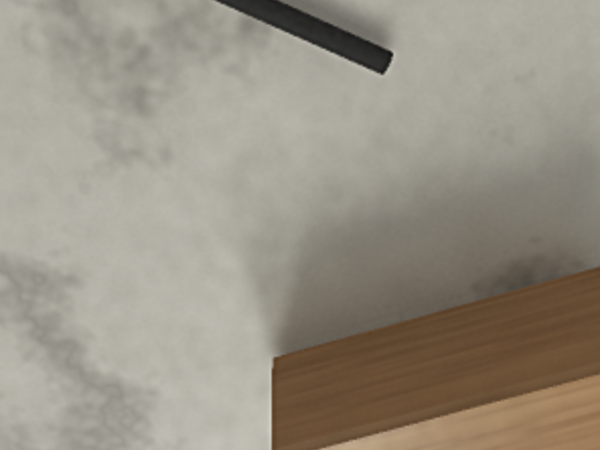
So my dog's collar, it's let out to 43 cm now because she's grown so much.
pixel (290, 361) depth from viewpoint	16 cm
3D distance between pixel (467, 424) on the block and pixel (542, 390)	1 cm
